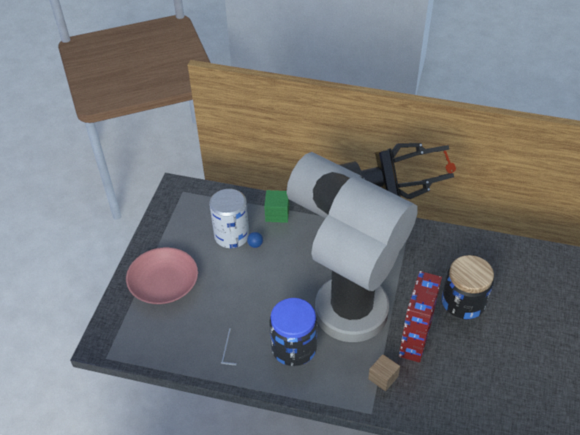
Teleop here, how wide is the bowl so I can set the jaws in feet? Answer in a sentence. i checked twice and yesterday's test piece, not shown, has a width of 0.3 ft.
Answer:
I'd estimate 0.5 ft.
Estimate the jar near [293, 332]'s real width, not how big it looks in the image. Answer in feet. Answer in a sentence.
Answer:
That'd be about 0.3 ft.
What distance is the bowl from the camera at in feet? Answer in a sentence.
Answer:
I'd estimate 5.1 ft.
